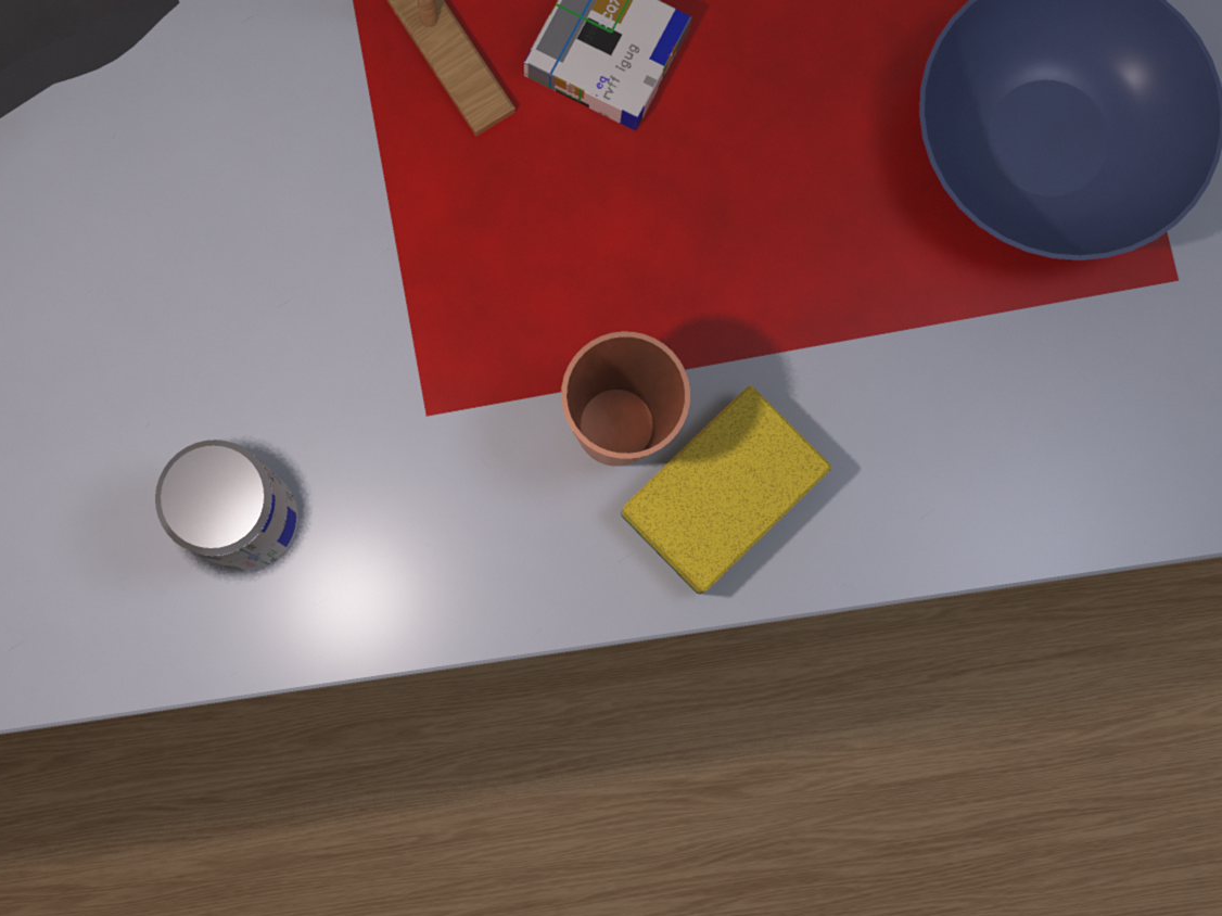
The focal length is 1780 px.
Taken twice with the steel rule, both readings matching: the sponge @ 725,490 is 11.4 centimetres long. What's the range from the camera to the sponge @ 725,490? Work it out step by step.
Real size ≈ 11.4 cm (given)
Endpoints: (658, 554), (790, 425)
Apparent size = √((790 - 658)² + (554 - 425)²) = 185 px
Depth = focal length · real size / apparent size = 1780 · 11.4 / 185 = 109.7 cm
